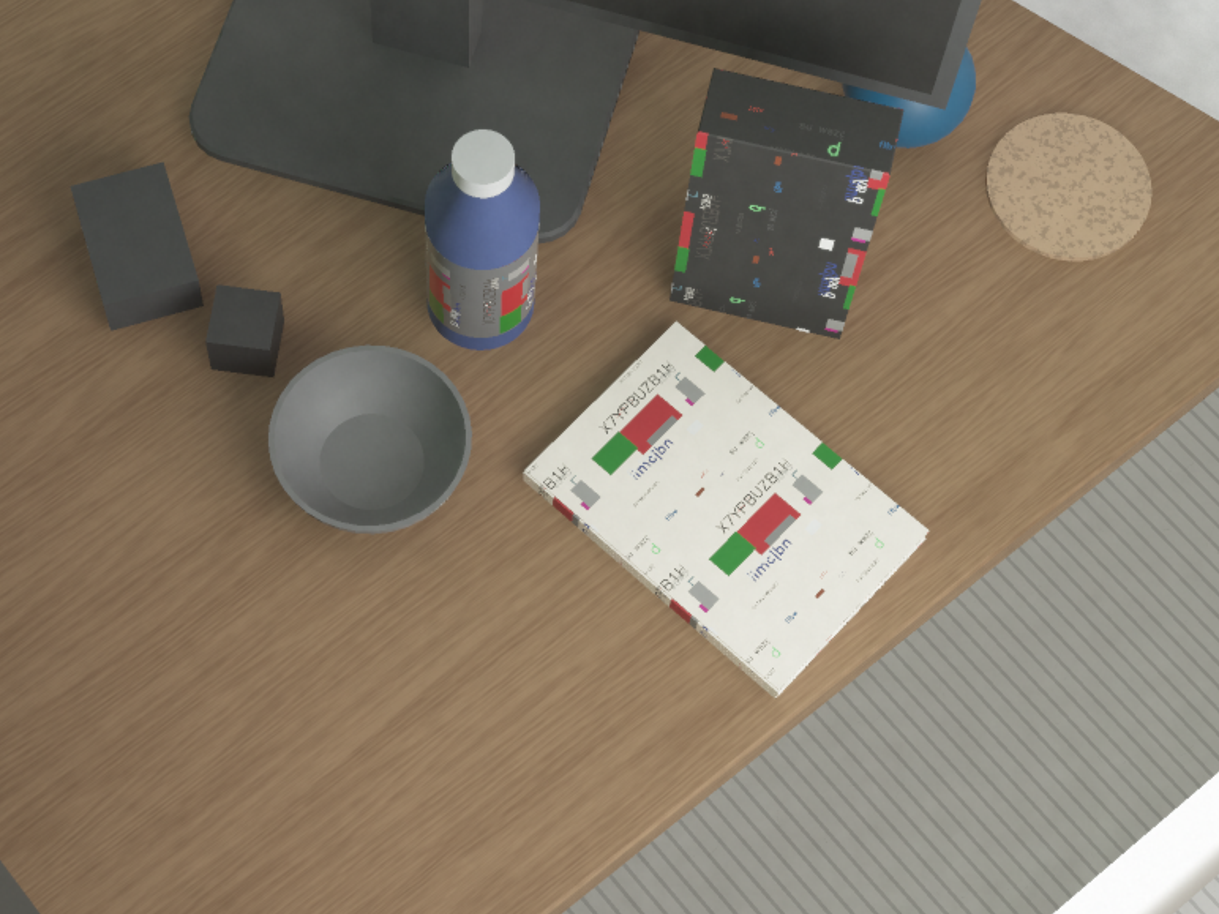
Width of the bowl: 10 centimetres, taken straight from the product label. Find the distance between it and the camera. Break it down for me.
Actual size ≈ 10.0 cm (given)
Endpoints: (269, 439), (471, 439)
Apparent size = 471 - 269 = 202 px
Focal length ≈ 2640 px
Depth = focal length * actual size / apparent size = 2640 * 10.0 / 202 = 130.7 cm
